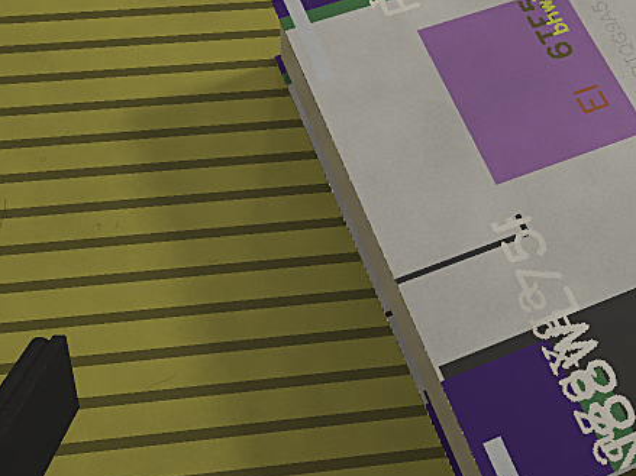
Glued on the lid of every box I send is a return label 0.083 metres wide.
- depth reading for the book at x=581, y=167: 0.239 metres
